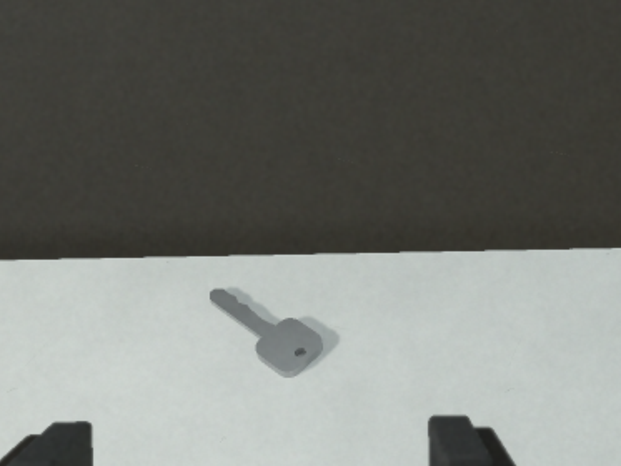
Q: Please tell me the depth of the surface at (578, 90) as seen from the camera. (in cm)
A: 53.1 cm
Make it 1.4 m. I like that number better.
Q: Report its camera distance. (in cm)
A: 53.1 cm
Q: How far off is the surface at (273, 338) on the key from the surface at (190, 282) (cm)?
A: 4.9 cm
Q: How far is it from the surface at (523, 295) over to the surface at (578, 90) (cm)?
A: 28.8 cm
